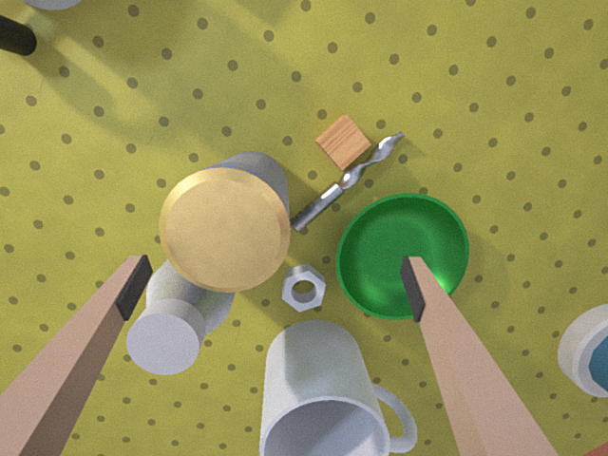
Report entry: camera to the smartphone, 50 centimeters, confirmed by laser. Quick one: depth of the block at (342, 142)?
23.1 centimeters.
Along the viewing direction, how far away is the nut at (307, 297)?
28.2 centimeters.
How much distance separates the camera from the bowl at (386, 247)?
27.8 centimeters.
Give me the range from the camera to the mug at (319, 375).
22.9 centimeters.
